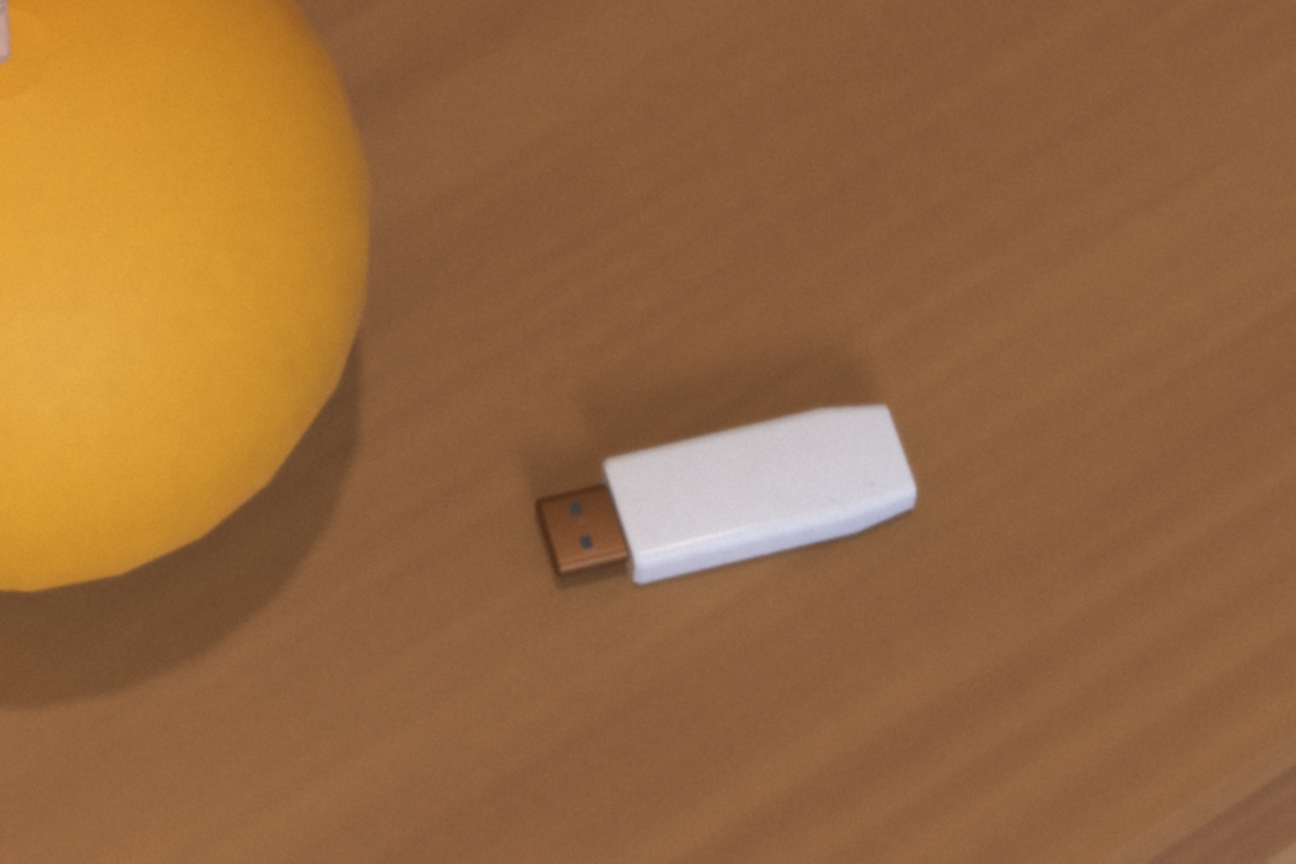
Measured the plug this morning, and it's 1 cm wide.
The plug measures 1 cm across.
